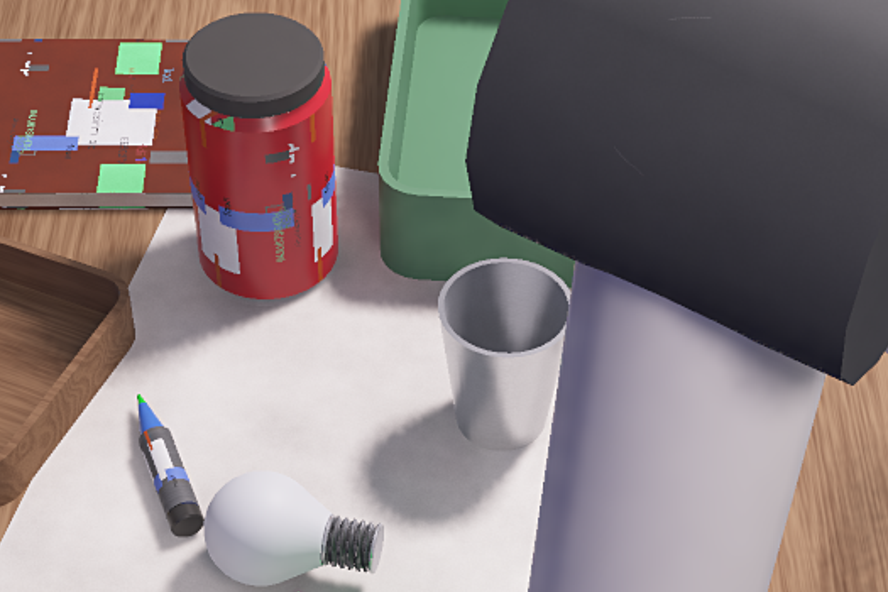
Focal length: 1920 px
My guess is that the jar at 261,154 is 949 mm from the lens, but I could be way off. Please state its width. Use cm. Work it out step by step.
Distance from the camera ~ 103.2 cm
Edges: (189, 159), (334, 151)
Apparent span = sqrt((334 - 189)**2 + (159 - 151)**2) = 145 px
Real span = distance from the camera * apparent span / focal length = 103.2 * 145 / 1920 = 7.8 cm
